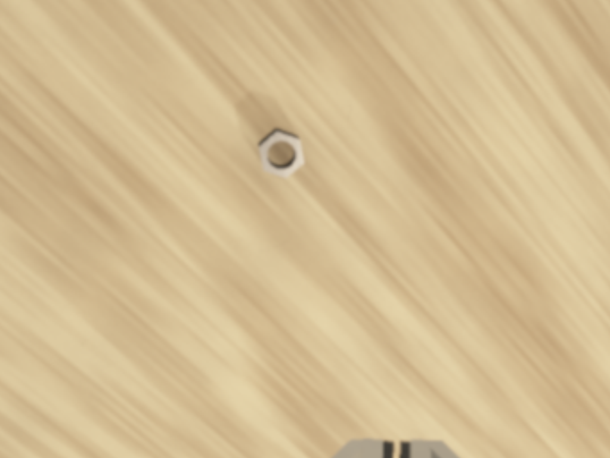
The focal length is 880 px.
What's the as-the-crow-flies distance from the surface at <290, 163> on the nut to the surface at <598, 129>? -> Roughly 103 millimeters.
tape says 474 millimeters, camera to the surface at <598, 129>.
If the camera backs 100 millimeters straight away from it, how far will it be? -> That comes to 574 millimeters.
